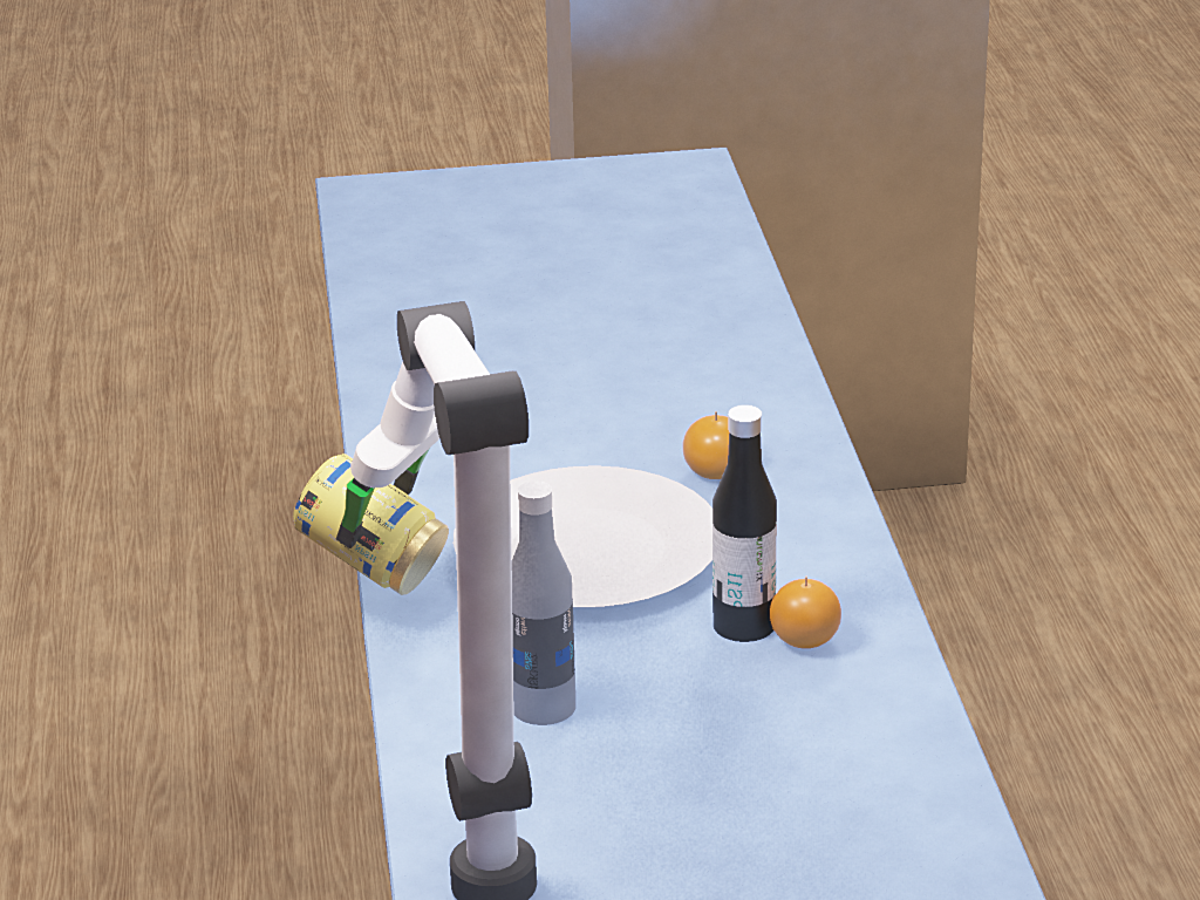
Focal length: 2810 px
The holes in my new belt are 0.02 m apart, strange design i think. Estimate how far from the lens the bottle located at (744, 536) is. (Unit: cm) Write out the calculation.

Physical size ~ 5.9 cm
Opposite edges: (713, 523), (776, 523)
Size in pixels = 776 - 713 = 63 px
Distance = focal length * physical size / size in pixels = 2810 * 5.9 / 63 = 263.2 cm
